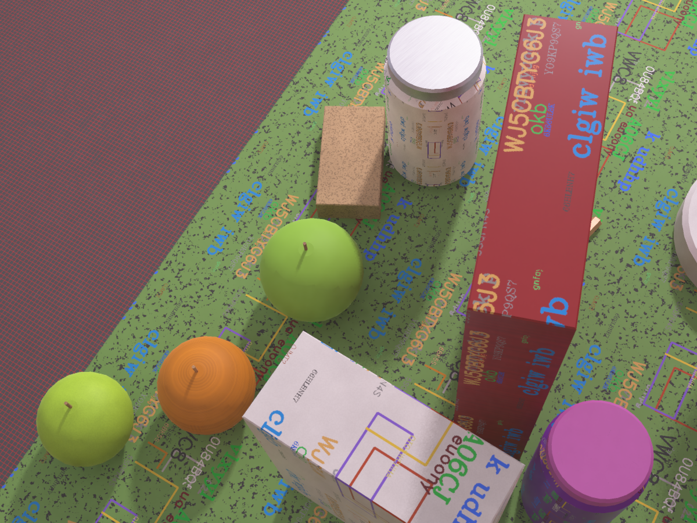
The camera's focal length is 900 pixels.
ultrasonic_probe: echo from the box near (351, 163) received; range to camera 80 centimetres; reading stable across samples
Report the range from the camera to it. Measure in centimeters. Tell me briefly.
Depth: 80 centimetres.
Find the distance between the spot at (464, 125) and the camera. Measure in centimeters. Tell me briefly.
73 centimetres.
